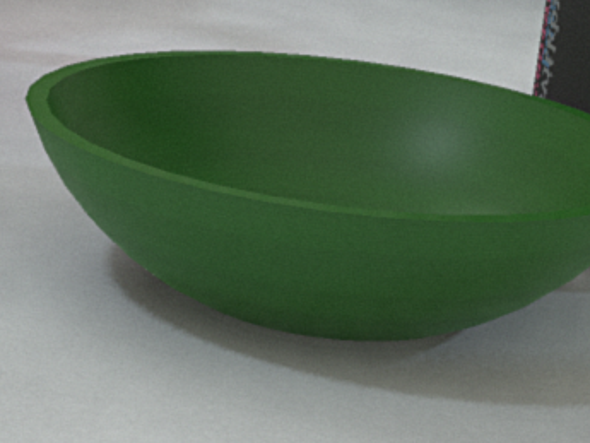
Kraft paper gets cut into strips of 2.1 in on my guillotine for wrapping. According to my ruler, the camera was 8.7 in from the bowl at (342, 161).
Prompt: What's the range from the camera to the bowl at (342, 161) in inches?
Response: 8.7 in

